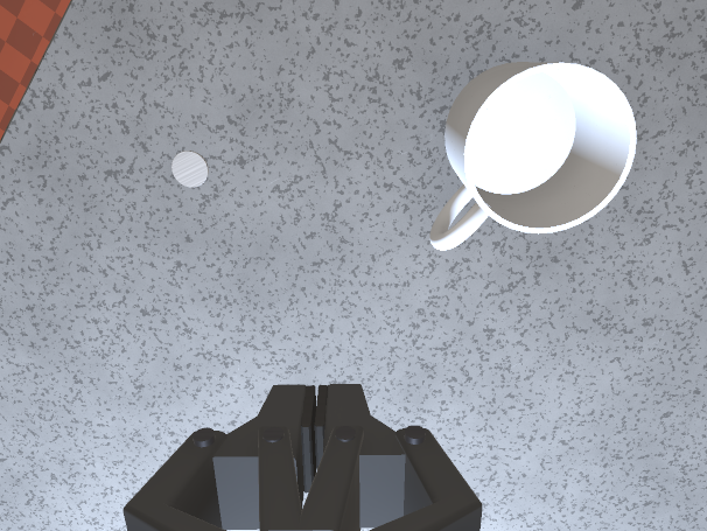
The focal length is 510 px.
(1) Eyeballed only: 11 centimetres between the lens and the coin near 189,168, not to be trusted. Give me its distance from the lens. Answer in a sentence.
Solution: The camera sees the coin near 189,168 at a depth of 33.2 centimetres.
